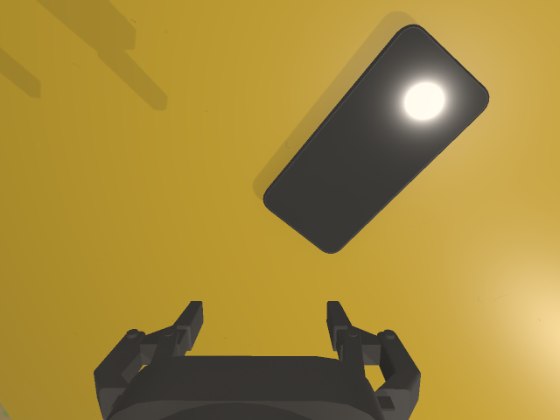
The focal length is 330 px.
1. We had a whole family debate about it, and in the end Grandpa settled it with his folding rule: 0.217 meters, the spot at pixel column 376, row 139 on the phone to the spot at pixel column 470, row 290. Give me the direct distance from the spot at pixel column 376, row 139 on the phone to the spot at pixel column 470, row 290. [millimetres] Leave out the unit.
217
